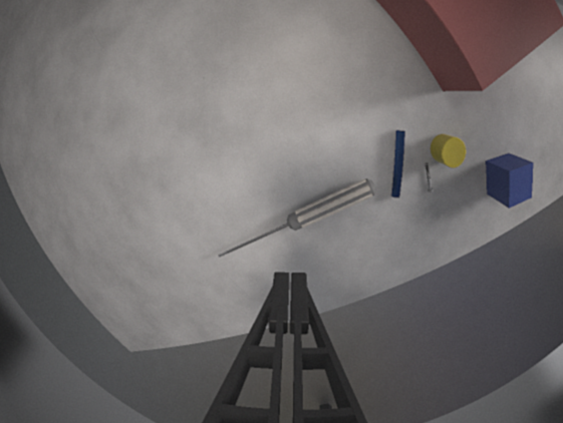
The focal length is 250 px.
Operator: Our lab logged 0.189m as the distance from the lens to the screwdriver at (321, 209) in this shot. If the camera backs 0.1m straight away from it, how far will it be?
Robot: 0.289m
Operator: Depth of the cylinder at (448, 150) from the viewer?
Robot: 0.155m
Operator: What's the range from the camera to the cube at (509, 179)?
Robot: 0.142m
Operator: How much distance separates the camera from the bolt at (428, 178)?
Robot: 0.182m
